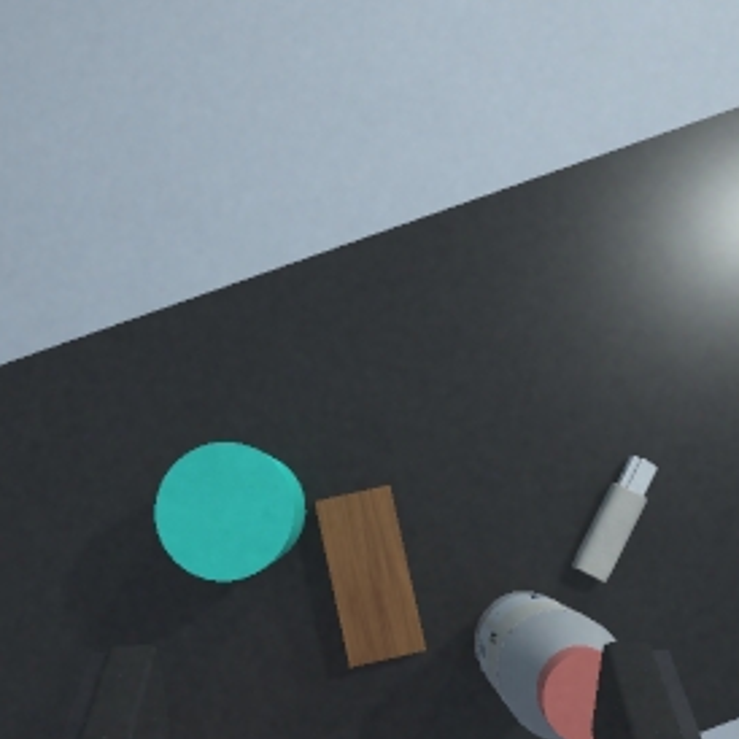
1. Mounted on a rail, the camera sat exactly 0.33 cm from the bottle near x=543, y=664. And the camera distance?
I think there's been a mix-up: it looks like 0.33 m, not 0.33 cm.
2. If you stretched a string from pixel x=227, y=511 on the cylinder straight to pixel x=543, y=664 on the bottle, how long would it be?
~0.129 m.
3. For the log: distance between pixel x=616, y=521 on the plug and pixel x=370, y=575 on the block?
~0.111 m.
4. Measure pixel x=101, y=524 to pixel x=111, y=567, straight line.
~0.02 m.
